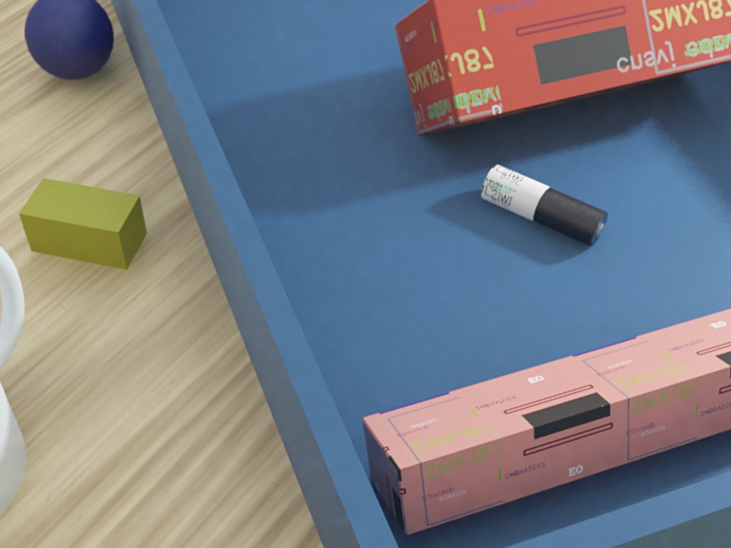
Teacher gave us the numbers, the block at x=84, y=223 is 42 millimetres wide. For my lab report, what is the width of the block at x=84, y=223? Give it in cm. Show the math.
Physical size = 4.2 cm (as stated)
Answer: 4.2 cm
